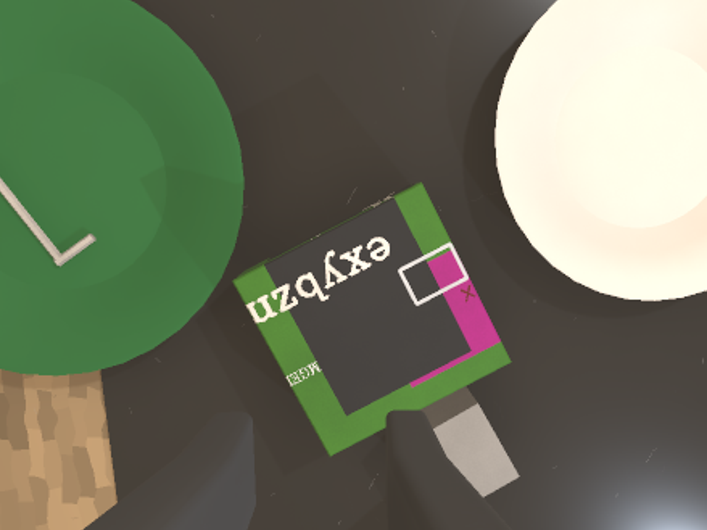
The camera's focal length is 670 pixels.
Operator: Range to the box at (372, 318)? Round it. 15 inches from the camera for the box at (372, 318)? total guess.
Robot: The depth is 12 inches.
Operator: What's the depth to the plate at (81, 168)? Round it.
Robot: The plate at (81, 168) sits about 13 inches away.
